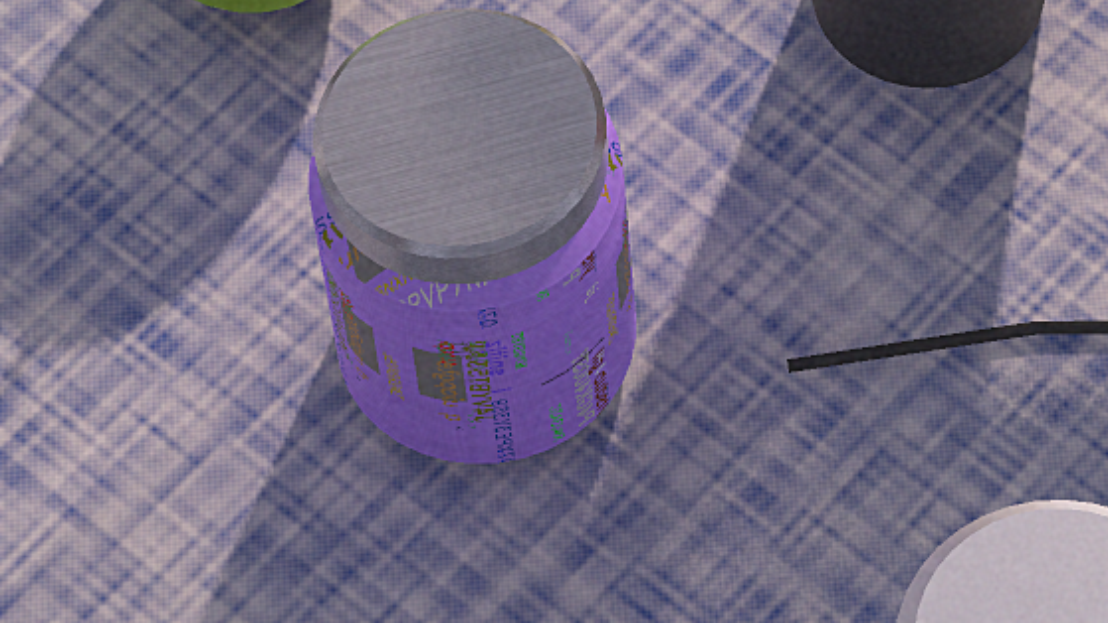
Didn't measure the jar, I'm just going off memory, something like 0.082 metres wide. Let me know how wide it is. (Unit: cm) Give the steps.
Depth ≈ 116.6 cm
Endpoints: (322, 262), (625, 209)
Span in pixels = √((625 − 322)² + (262 − 209)²) = 308 px
Focal length ≈ 5340 px
Physical span = depth × span in pixels ÷ focal length = 116.6 × 308 ÷ 5340 = 6.7 cm
